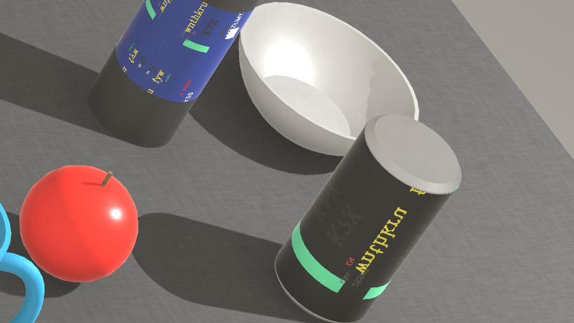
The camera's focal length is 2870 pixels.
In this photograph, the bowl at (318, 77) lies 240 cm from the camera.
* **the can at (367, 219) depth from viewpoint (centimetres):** 211
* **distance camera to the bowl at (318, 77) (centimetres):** 240
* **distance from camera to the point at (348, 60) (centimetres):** 240
